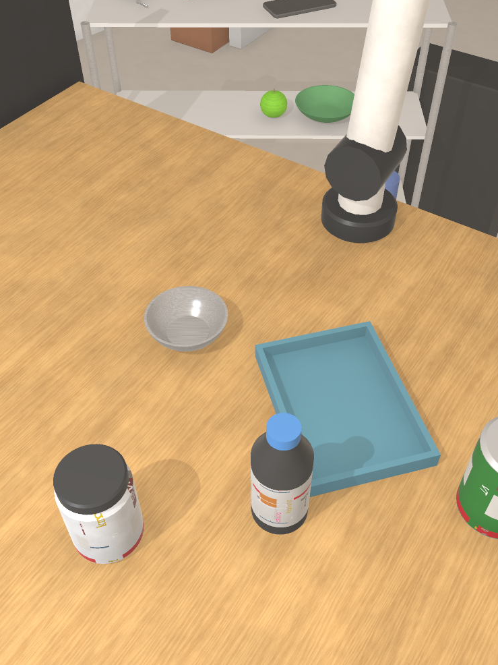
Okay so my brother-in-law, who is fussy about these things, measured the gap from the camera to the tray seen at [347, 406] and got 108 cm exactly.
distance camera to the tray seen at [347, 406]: 108 cm
